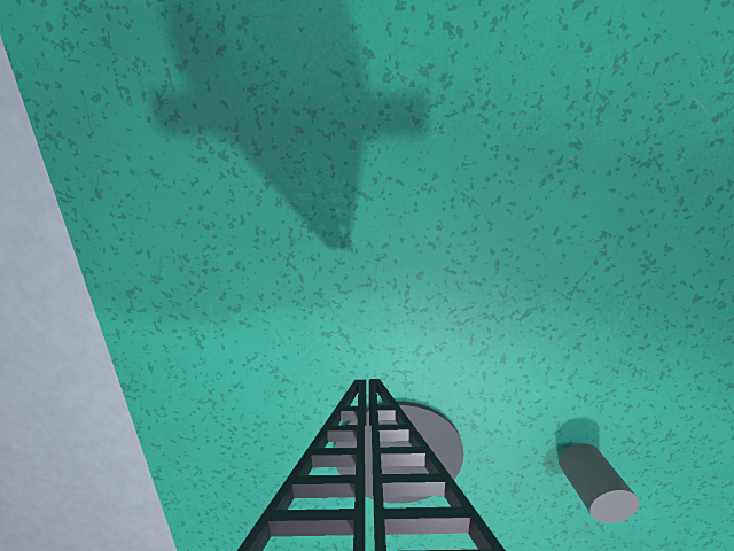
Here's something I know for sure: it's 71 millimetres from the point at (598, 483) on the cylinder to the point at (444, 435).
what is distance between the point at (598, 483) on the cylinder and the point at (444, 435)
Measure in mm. I get 71 millimetres.
